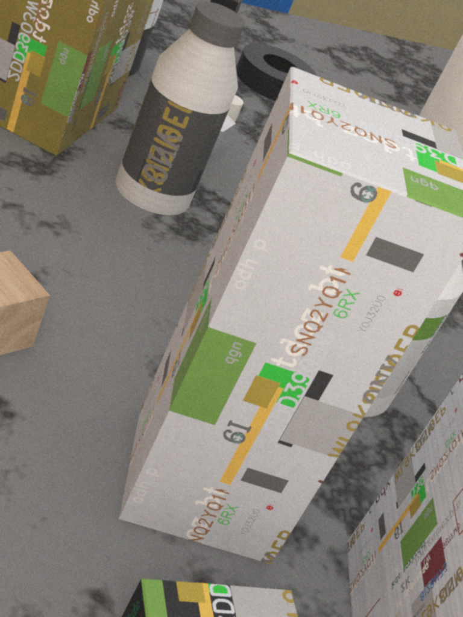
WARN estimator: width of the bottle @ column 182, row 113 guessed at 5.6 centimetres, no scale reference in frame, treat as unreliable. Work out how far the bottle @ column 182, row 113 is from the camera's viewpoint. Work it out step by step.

True size ~ 4.9 cm
Edge pixels: (146, 93), (223, 122)
Size in the image = sqrt((223 - 146)**2 + (122 - 93)**2) = 82 px
Focal length ~ 990 px
Depth = focal length * true size / size in the image = 990 * 4.9 / 82 = 59.2 cm
